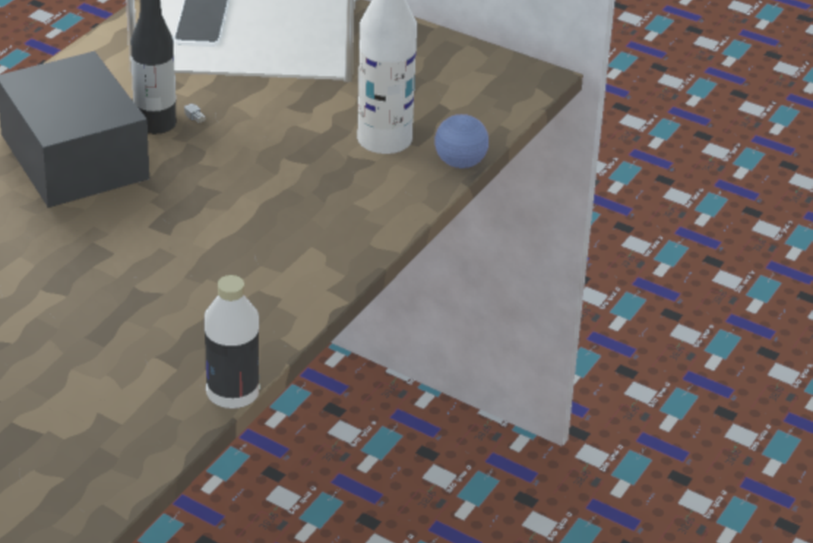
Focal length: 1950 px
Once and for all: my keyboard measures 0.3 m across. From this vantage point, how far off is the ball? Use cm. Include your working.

Physical size ≈ 6.9 cm
Edge pixels: (436, 141), (487, 141)
Size in pixels = 487 - 436 = 51 px
Distance = focal length * physical size / size in pixels = 1950 * 6.9 / 51 = 263.8 cm
